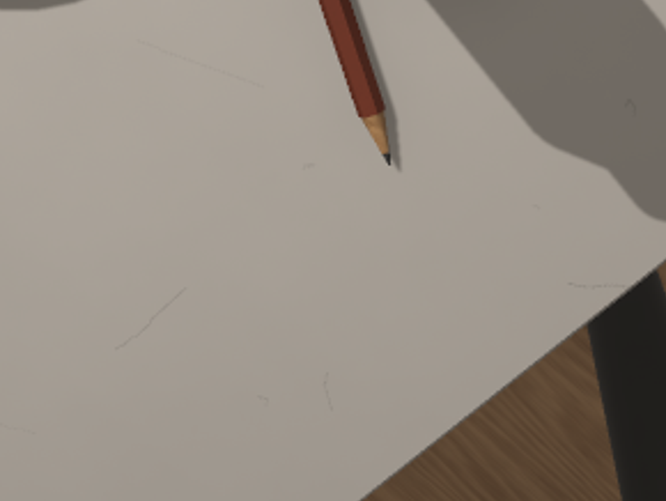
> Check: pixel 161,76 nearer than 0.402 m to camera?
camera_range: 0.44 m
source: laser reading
No.
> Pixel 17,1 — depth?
0.435 m.
